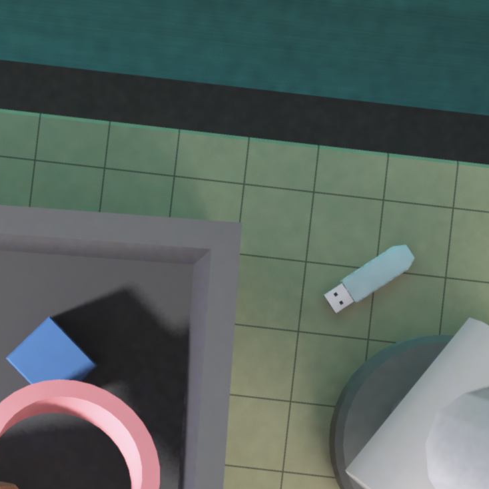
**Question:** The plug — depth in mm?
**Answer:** Looks like 1189 millimeters.

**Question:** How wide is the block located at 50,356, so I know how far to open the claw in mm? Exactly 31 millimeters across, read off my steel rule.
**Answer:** 31 millimeters, going by the figure you gave.

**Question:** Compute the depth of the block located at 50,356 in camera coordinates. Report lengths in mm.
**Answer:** 1156 millimeters.

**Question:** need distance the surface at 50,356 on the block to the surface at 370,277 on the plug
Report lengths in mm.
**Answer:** 177 millimeters

